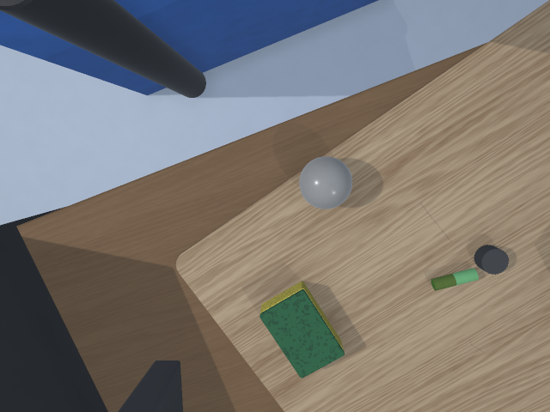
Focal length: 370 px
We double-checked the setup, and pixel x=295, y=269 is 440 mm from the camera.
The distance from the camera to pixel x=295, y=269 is 440 mm.
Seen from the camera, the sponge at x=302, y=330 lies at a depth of 418 mm.
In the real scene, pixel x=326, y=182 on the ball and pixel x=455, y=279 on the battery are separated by 194 mm, point to point.
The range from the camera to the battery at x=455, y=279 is 421 mm.
